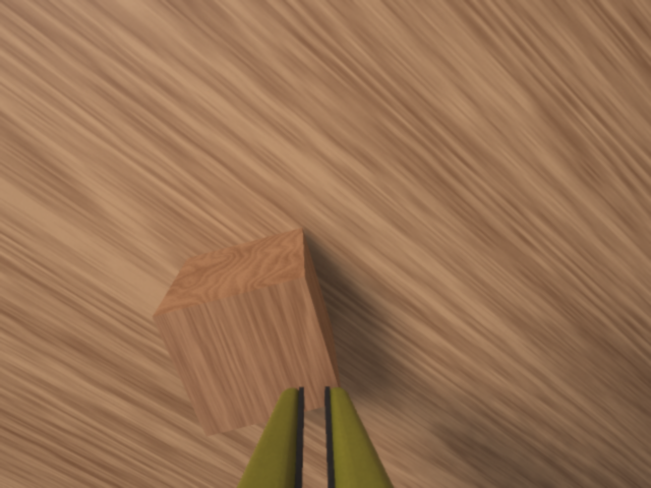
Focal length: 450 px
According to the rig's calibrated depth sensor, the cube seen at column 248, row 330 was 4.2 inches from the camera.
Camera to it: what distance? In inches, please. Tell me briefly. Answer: It's 4.2 inches, as stated.
